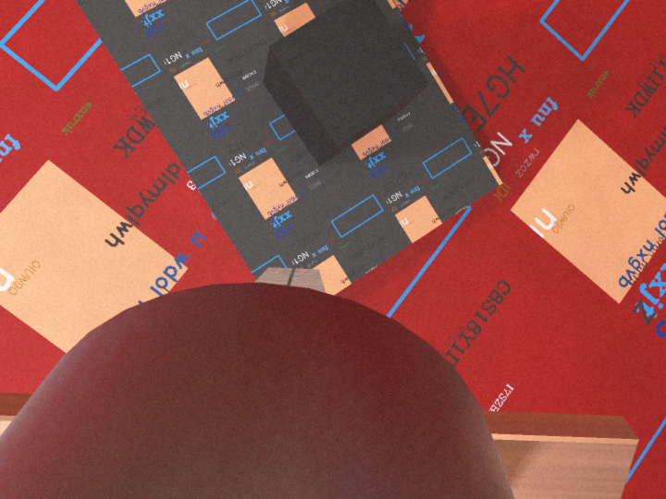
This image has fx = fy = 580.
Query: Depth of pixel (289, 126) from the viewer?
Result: 28.6 cm.
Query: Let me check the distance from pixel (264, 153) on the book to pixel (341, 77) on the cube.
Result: 6.1 cm.
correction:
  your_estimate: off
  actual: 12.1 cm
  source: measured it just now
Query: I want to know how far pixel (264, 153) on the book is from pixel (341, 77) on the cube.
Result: 12.1 cm.
